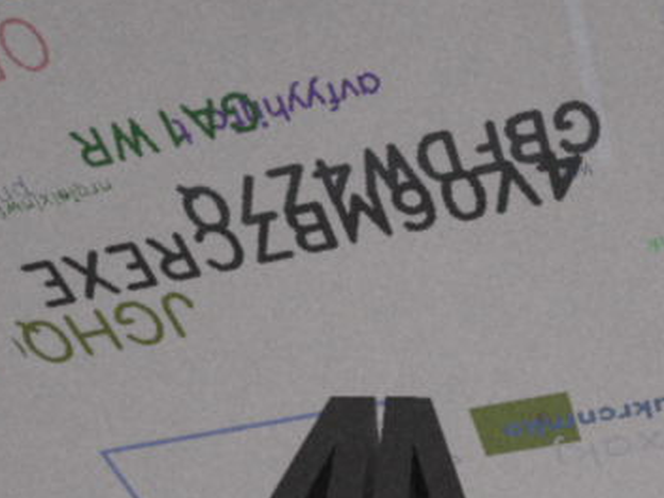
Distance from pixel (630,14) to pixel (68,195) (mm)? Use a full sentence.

The segment joining pixel (68,195) and pixel (630,14) has a length of 71 millimetres.

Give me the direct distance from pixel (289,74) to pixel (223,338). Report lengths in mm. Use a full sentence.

From pixel (289,74) to pixel (223,338) it is 42 millimetres.

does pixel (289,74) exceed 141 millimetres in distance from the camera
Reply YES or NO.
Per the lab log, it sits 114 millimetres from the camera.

NO

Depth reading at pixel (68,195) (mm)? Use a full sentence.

The camera is separated from pixel (68,195) by 128 millimetres.

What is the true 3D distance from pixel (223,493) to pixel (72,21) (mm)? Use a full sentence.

Measured in 3D, the distance from pixel (223,493) to pixel (72,21) is 79 millimetres.

